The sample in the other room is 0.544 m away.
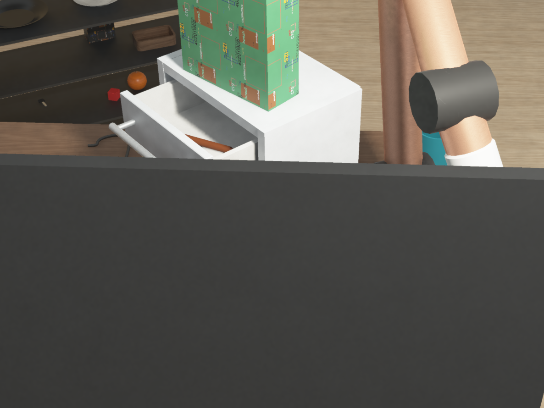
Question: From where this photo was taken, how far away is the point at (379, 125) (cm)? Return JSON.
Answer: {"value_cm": 335.3}

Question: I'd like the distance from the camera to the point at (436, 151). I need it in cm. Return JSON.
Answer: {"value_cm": 164.6}

